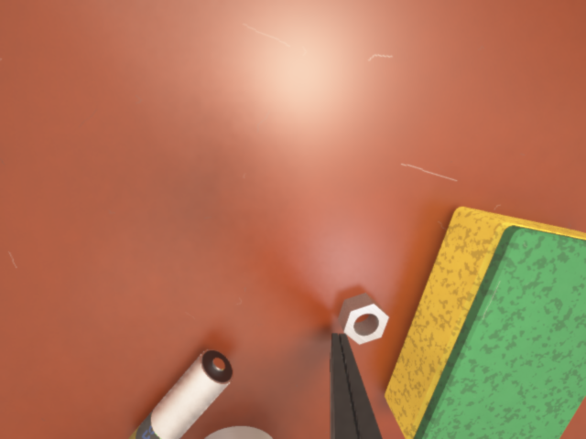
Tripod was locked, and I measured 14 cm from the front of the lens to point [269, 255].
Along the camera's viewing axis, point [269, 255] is 14 cm out.
